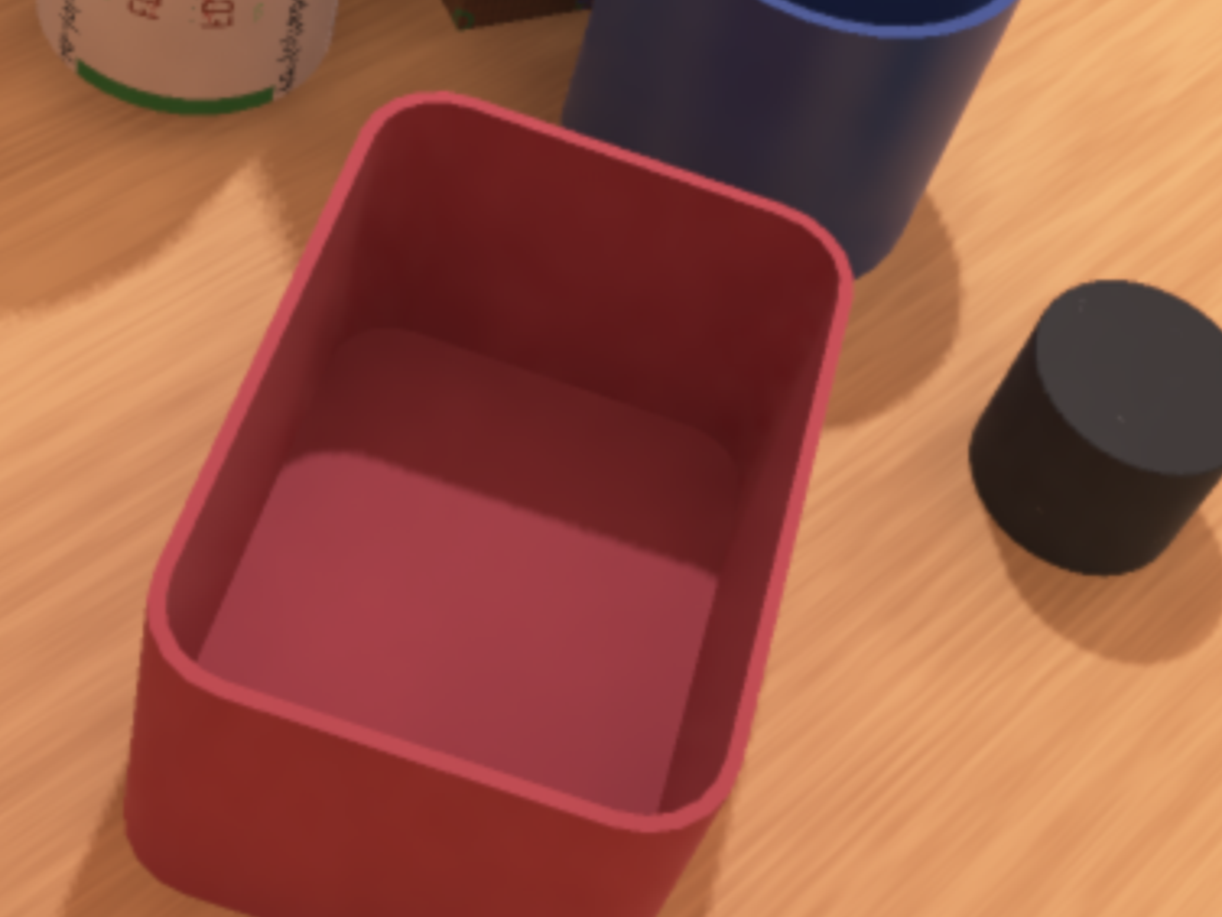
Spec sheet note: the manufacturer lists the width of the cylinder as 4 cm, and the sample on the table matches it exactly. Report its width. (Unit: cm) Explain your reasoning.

True size = 4.0 cm (given)
So the width is 4.0 cm.
